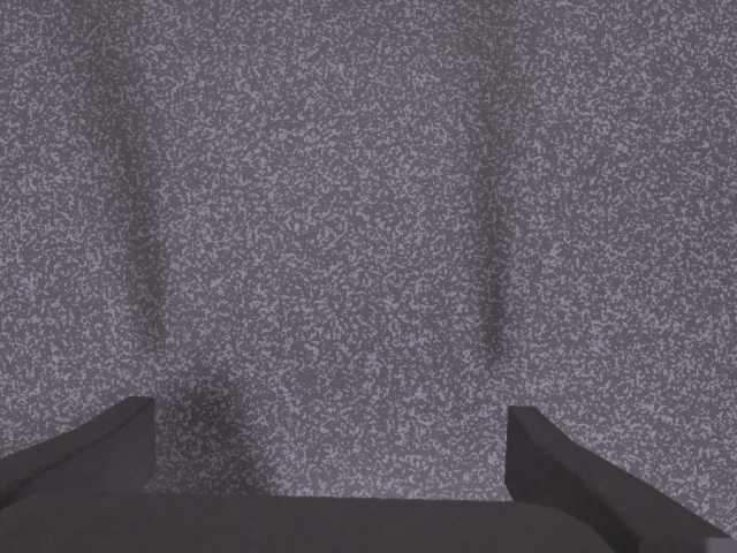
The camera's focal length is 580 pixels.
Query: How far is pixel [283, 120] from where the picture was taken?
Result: approximately 19.1 cm
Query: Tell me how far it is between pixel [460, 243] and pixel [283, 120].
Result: approximately 7 cm
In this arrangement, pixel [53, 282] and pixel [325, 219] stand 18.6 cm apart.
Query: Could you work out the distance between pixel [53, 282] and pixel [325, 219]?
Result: 18.6 cm
